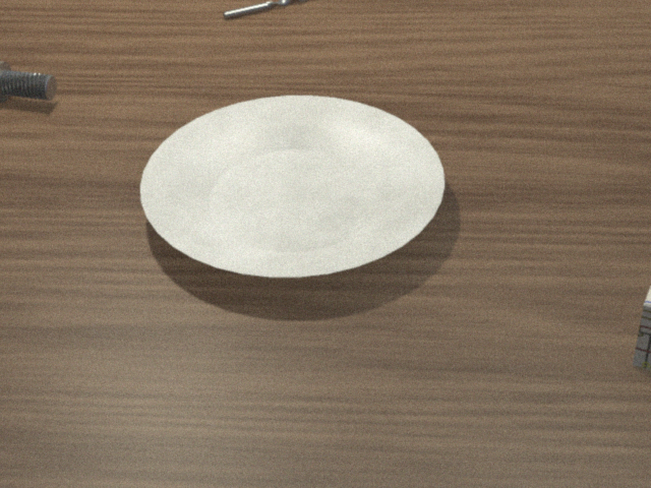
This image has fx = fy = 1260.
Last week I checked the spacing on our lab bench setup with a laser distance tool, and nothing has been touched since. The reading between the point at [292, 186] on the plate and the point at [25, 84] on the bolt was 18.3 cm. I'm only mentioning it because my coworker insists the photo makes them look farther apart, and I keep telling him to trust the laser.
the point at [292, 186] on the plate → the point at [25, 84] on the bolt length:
18.3 cm
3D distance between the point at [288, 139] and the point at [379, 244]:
11.5 cm
